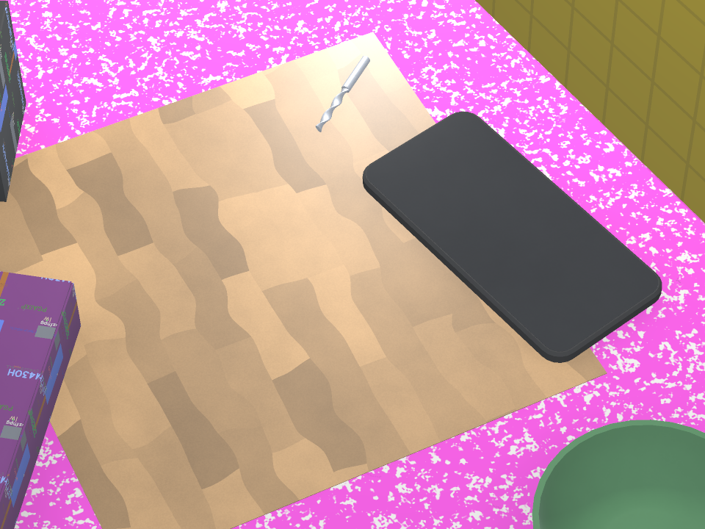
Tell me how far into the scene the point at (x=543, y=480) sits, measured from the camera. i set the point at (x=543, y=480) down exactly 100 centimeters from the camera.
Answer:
100 centimeters
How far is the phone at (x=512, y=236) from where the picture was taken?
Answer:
111.2 centimeters
